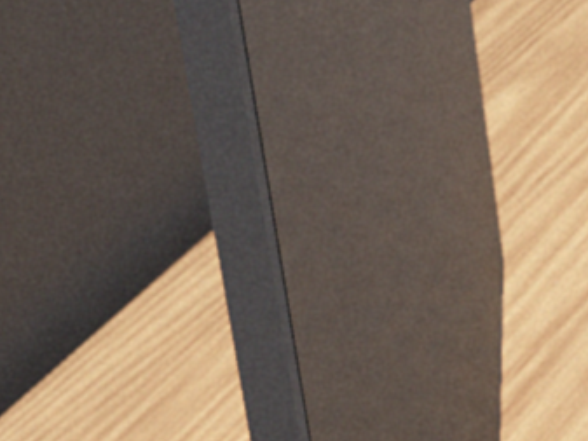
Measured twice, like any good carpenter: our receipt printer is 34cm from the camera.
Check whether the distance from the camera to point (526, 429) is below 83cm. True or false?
false
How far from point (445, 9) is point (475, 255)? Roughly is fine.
7cm
